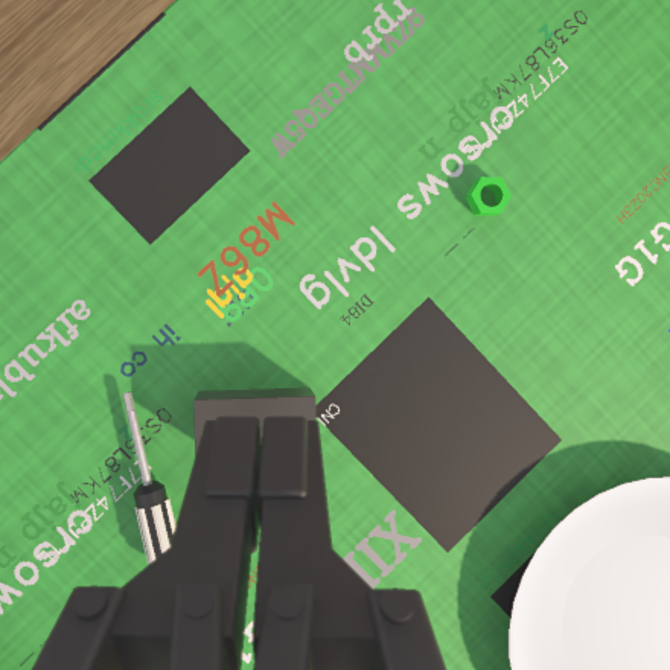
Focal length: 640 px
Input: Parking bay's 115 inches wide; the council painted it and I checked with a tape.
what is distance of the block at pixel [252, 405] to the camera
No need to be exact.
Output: The depth is 13 inches.
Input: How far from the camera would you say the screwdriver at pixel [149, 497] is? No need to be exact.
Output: About 13 inches from the camera.
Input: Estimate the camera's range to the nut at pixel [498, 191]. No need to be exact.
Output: Close to 14 inches.
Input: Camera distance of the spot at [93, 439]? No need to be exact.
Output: Its depth is about 13 inches.
